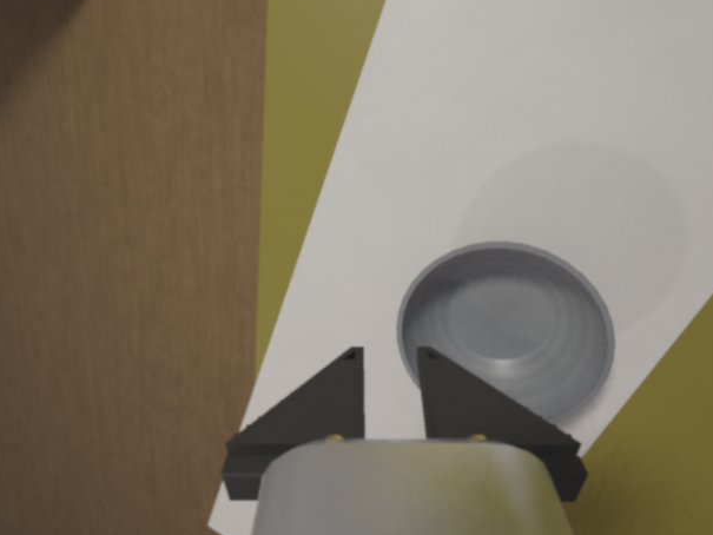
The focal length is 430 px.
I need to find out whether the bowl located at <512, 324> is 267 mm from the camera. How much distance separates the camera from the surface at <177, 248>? About 1332 mm.
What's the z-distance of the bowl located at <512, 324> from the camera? It's about 245 mm away.
